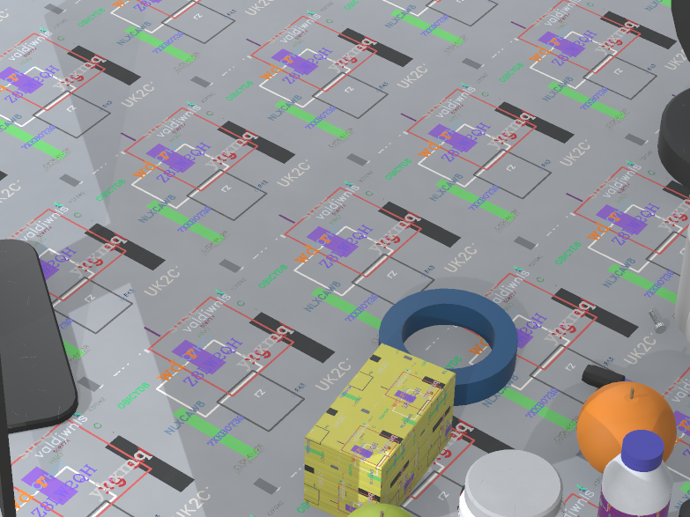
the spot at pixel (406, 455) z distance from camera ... 6 ft
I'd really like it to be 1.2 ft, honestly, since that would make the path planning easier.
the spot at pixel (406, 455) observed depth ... 6 ft
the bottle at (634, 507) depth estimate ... 5.8 ft
